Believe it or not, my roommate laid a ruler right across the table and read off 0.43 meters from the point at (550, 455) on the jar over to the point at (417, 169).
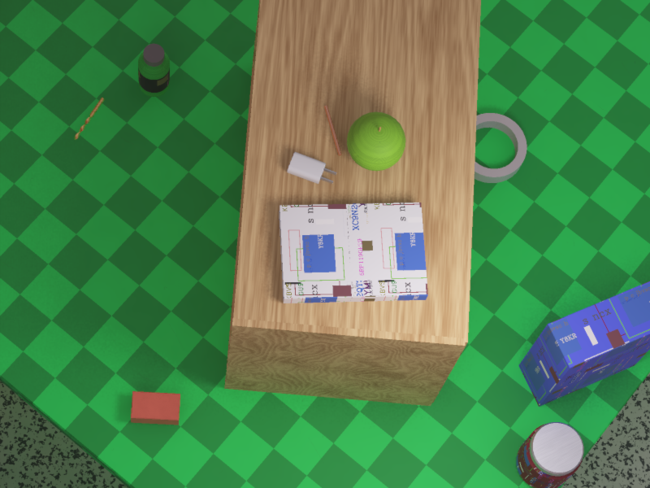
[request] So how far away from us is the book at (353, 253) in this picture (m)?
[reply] 2.2 meters
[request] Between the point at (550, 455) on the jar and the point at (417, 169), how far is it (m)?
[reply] 0.43 meters
